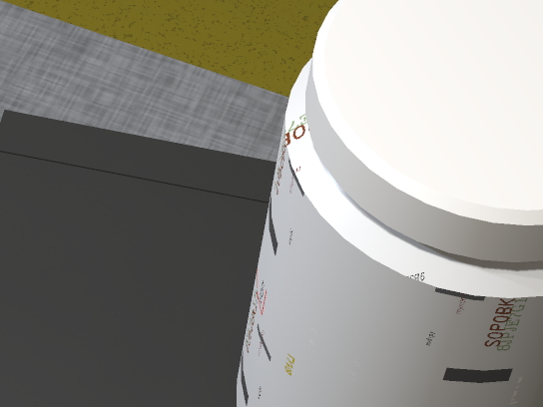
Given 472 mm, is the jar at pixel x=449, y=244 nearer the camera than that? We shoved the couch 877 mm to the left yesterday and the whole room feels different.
Yes

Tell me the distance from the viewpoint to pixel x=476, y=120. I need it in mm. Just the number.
374

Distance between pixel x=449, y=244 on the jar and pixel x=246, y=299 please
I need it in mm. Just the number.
132

